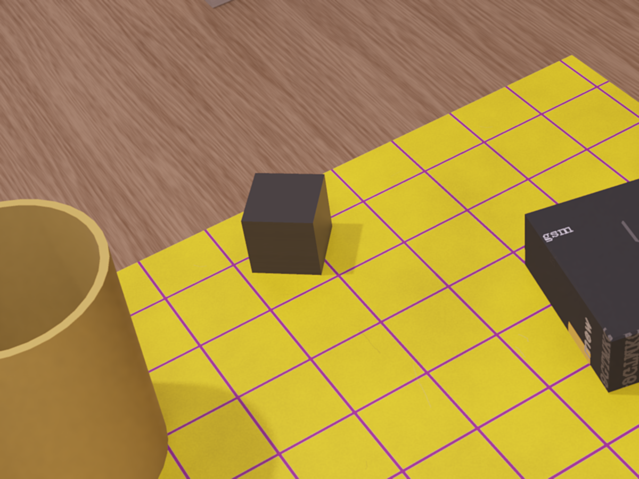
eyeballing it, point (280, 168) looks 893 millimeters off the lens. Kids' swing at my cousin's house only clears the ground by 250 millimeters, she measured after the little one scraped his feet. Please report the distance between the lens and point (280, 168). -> The distance between the lens and point (280, 168) is 1672 millimeters.
